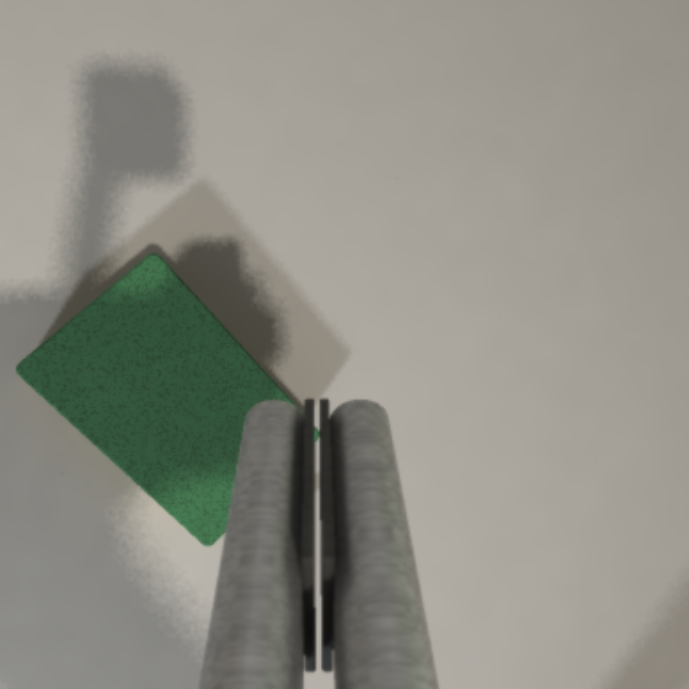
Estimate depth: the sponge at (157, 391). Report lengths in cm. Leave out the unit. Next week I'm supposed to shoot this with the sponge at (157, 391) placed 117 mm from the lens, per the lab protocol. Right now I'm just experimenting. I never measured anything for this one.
23
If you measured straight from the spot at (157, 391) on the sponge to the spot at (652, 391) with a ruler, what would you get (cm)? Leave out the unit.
32.6
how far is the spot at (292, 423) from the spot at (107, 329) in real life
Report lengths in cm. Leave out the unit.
16.7
